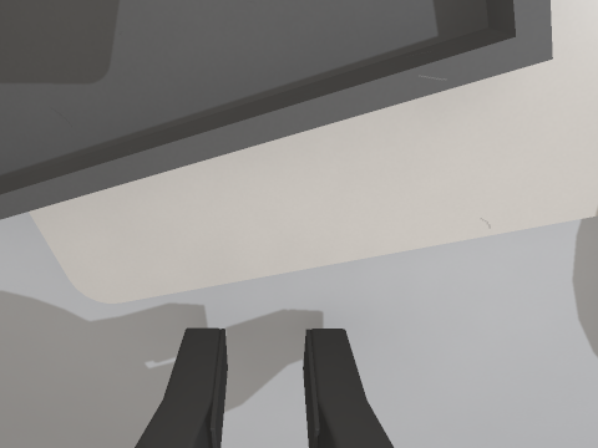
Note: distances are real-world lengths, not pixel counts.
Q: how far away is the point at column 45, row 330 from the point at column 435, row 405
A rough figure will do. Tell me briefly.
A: About 12 cm apart.
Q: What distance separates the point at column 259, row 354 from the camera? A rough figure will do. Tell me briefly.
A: Roughly 13 cm.
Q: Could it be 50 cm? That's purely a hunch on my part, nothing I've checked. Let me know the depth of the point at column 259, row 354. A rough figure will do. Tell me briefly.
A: That's 13 cm.
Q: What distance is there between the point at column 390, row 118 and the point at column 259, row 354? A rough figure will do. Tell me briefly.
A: It comes to 8 cm.
